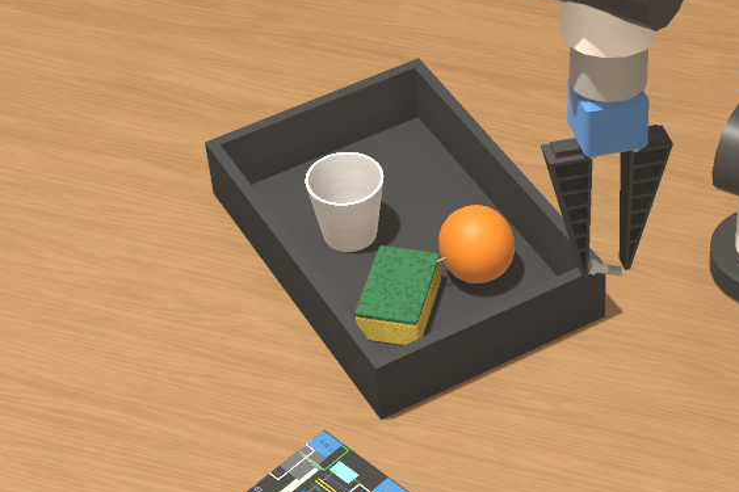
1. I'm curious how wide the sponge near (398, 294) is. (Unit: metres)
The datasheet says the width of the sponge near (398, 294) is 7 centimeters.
0.07 metres
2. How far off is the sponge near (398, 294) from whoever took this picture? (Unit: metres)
2.11 metres
